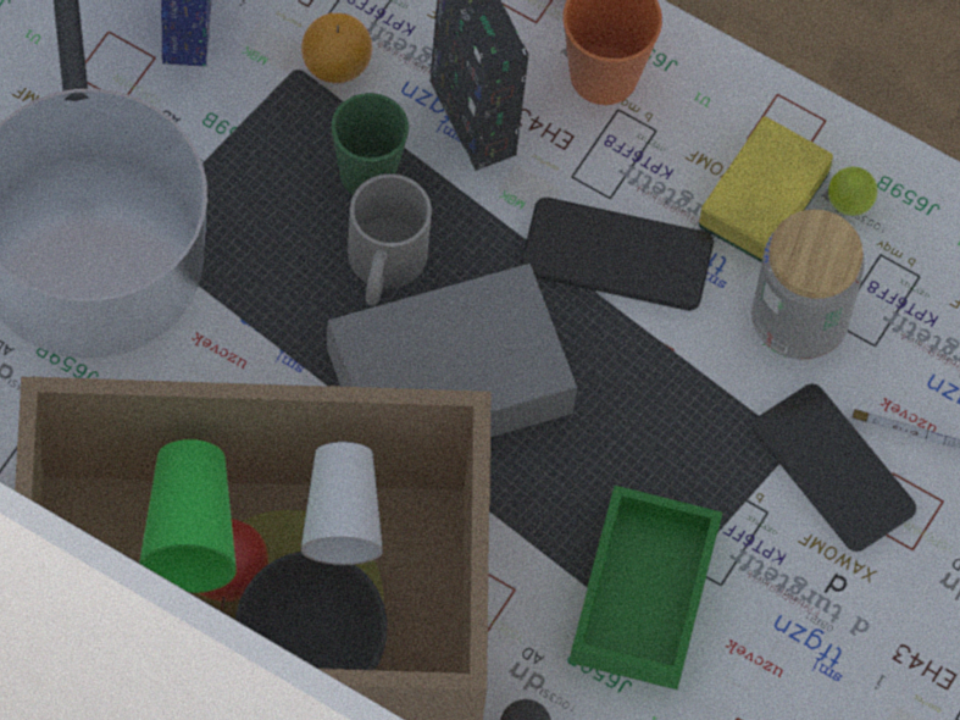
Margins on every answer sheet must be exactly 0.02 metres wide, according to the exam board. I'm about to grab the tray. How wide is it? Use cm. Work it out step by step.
Depth ≈ 414.6 cm
Edge pixels: (591, 574), (699, 601)
Span in pixels = sqrt((699 - 591)^2 + (601 - 574)^2) = 111 px
Focal length ≈ 4990 px
Real span = depth * span in pixels / focal length = 414.6 * 111 / 4990 = 9.2 cm
